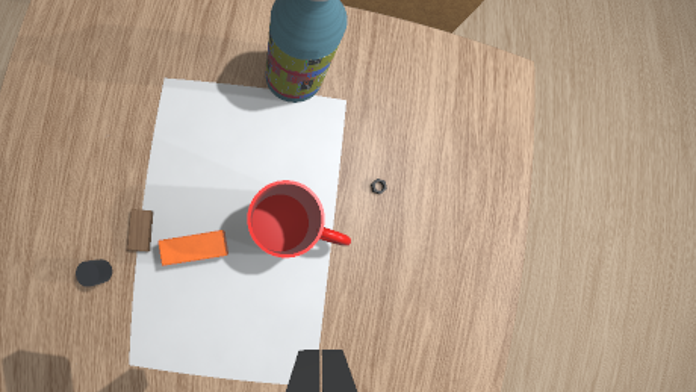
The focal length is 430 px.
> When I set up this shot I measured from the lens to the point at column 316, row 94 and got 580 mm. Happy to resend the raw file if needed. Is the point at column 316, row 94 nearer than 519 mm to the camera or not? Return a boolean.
False
